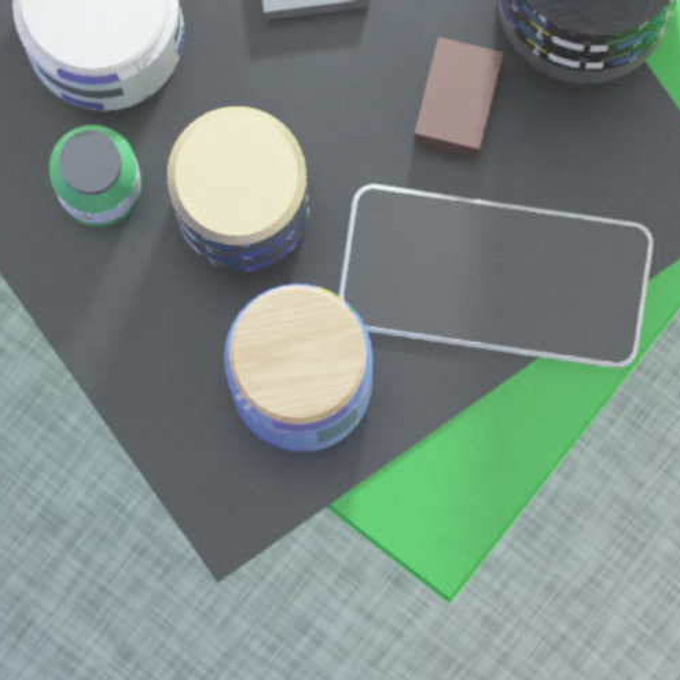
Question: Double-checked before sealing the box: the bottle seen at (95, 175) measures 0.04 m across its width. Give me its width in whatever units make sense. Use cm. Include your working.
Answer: Real size: about 4.0 cm (your figure)
Answer: 4.0 cm
